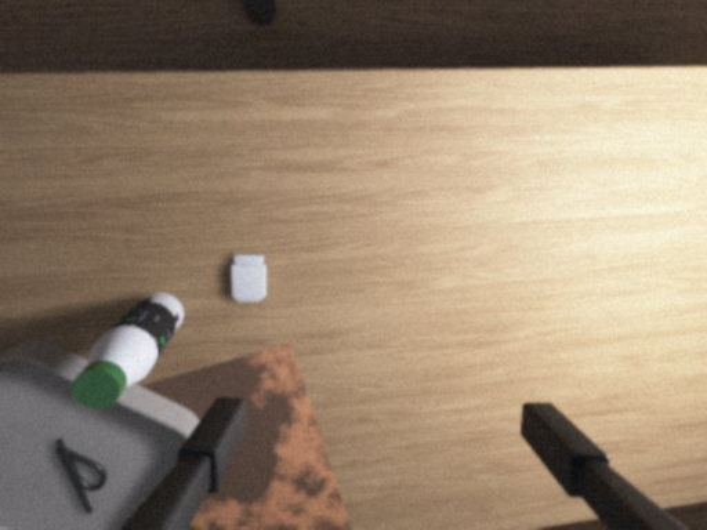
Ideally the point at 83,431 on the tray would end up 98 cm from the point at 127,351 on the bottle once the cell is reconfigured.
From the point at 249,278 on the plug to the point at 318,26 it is 104.9 cm.
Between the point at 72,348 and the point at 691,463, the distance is 78.8 cm.
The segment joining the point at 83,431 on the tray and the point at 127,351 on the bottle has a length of 20.2 cm.
